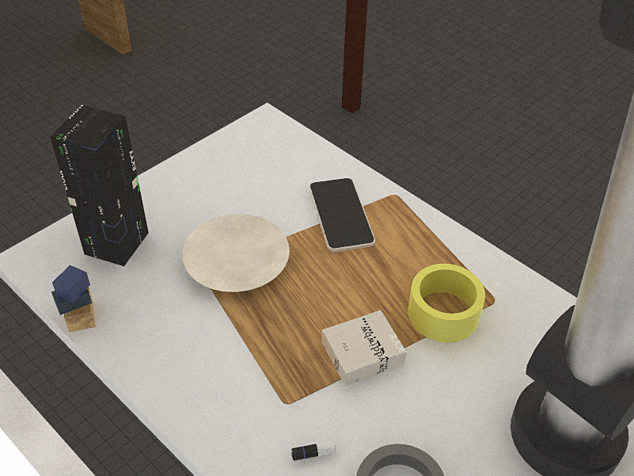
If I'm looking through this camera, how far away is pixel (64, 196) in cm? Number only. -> 226
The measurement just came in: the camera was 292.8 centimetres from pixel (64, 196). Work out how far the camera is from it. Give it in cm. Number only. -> 292.8
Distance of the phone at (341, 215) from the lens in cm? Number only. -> 153.1
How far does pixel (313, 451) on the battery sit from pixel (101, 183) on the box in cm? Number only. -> 55.5
